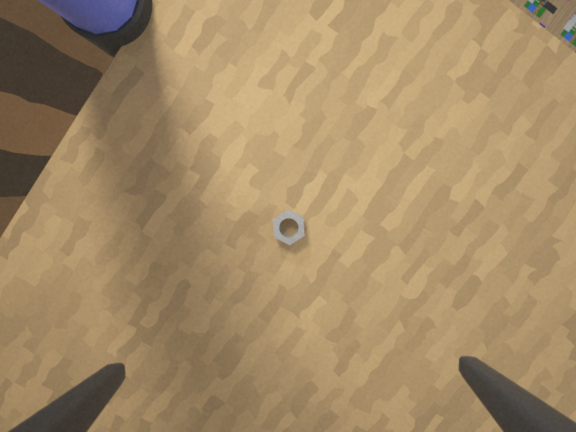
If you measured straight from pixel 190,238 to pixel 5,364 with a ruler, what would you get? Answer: I get 26.2 centimetres.
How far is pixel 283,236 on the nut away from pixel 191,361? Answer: Just about 18.4 centimetres.
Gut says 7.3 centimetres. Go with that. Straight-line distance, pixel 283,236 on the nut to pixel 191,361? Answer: Approximately 18.4 centimetres.
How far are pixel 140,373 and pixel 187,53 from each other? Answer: Somewhere around 36 centimetres.
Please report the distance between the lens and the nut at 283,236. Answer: The depth is 34.5 centimetres.
